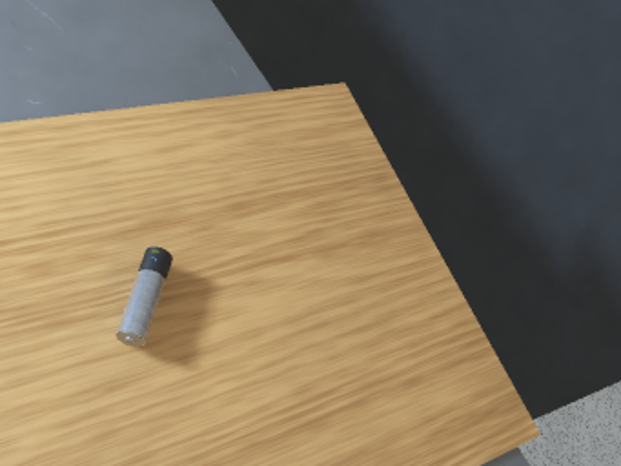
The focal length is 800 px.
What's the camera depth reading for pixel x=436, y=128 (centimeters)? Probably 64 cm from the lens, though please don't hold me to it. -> 87.4 cm
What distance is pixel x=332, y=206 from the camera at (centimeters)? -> 47.6 cm
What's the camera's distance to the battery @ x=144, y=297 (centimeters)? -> 37 cm
